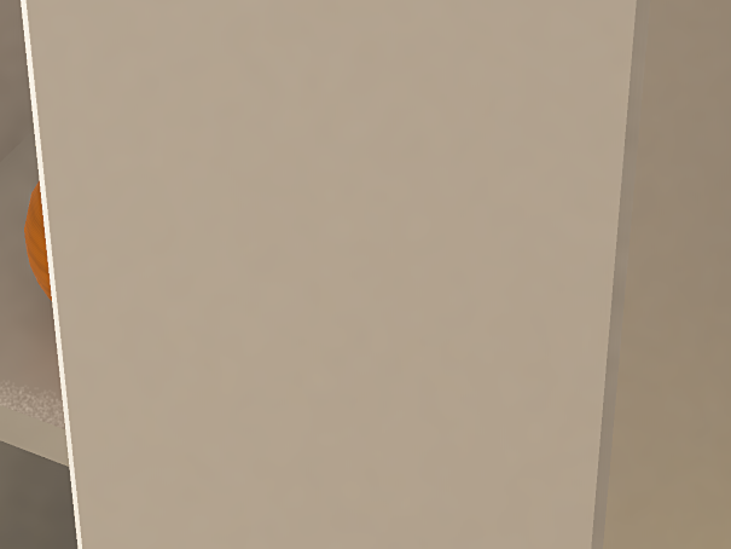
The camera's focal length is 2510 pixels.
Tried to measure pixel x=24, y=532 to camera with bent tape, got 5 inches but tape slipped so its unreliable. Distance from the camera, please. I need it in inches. 35 inches
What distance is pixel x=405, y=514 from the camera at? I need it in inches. 23 inches
